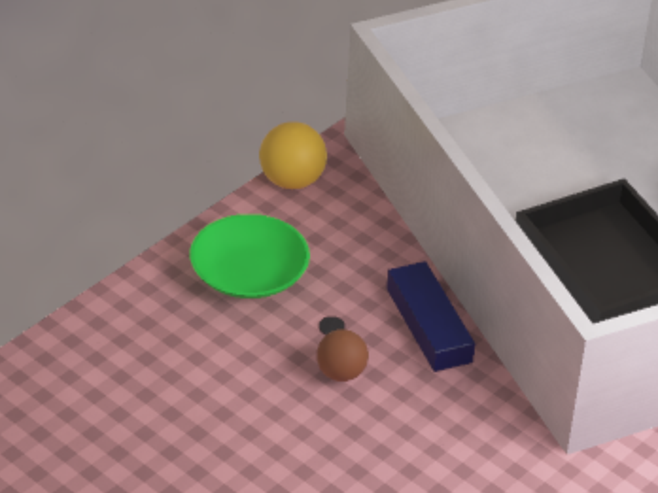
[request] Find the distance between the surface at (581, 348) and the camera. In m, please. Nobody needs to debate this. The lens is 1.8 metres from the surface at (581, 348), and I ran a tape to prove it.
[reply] 1.8
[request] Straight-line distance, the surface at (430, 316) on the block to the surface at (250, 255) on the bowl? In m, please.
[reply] 0.19
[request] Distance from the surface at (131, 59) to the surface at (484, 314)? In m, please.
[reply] 1.94
